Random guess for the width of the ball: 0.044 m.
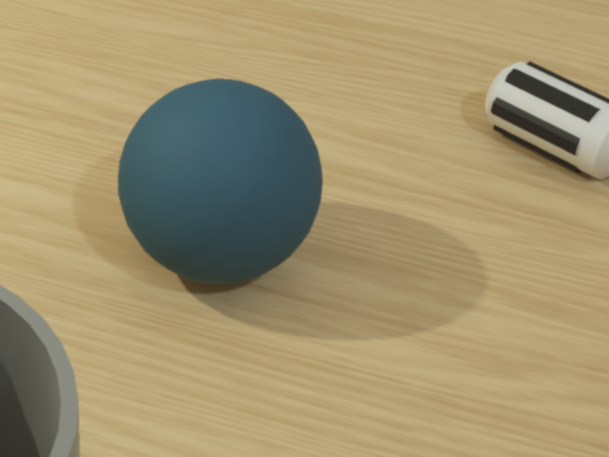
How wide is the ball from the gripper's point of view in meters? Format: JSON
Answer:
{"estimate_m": 0.056}
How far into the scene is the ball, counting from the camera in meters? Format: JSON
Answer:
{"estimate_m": 0.417}
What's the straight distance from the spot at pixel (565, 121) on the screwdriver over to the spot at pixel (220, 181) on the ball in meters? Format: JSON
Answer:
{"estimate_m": 0.135}
